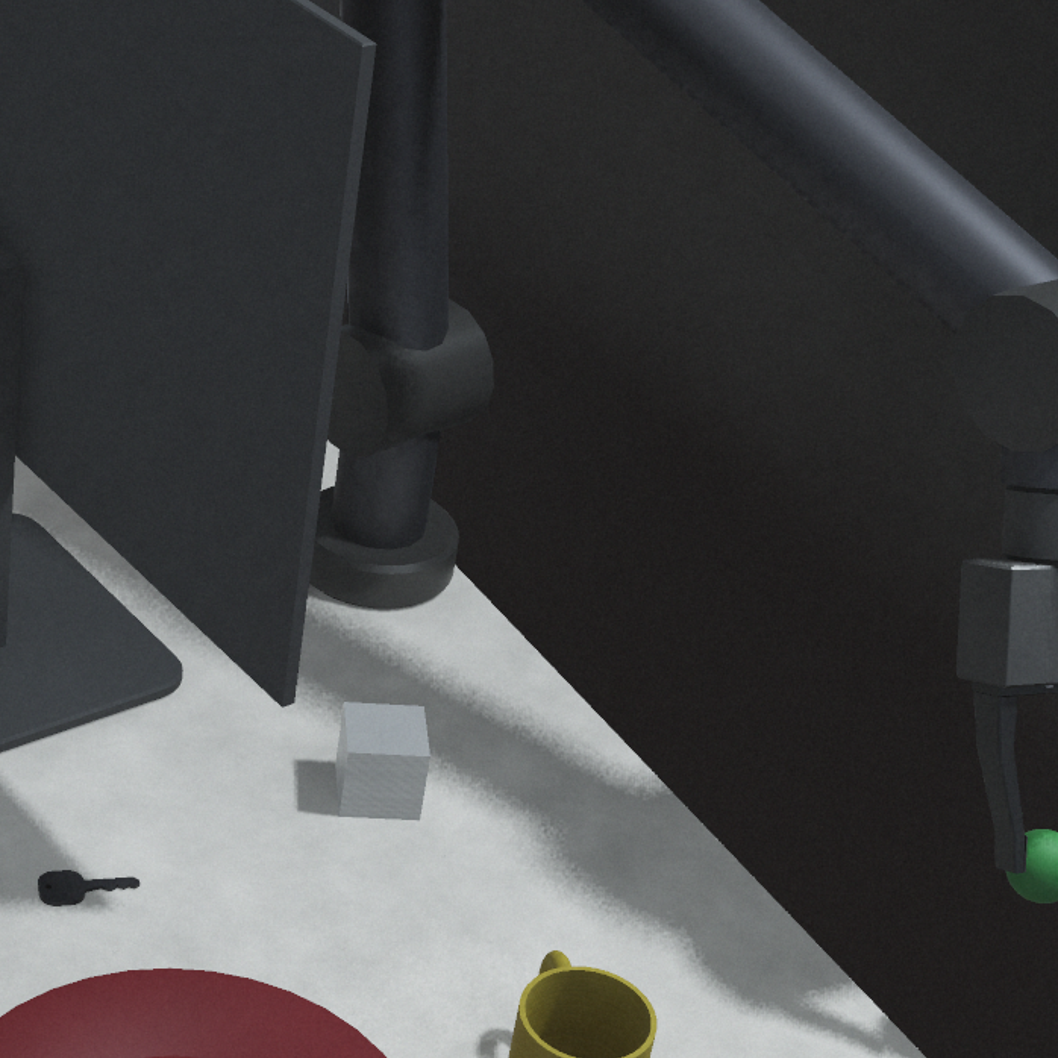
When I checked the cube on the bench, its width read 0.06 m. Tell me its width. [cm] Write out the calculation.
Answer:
Real size = 6.0 cm (given)
Answer: 6.0 cm
